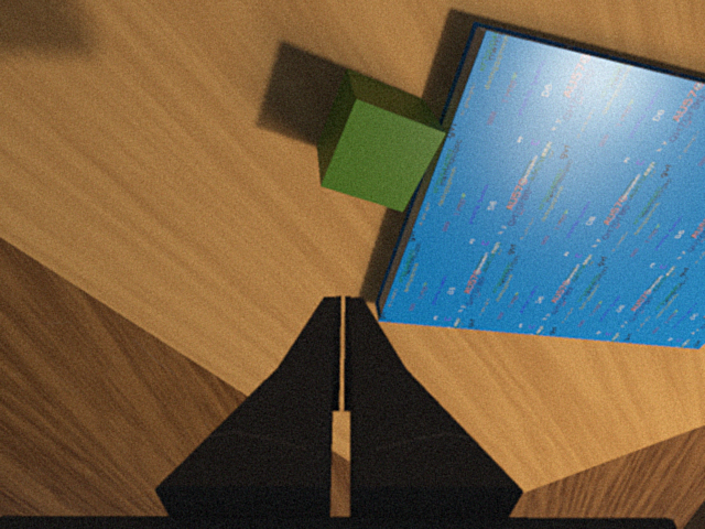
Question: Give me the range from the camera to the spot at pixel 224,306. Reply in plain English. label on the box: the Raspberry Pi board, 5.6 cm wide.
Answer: It's about 28.2 cm away.

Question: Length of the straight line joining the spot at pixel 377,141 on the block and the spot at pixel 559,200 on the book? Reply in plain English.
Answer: ~11.2 cm

